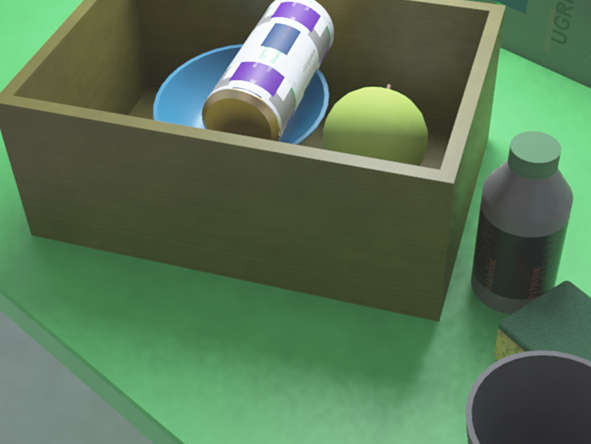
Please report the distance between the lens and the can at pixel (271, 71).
The depth at the can at pixel (271, 71) is 624 millimeters.
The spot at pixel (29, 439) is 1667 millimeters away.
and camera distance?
The depth at the spot at pixel (29, 439) is 1667 millimeters.
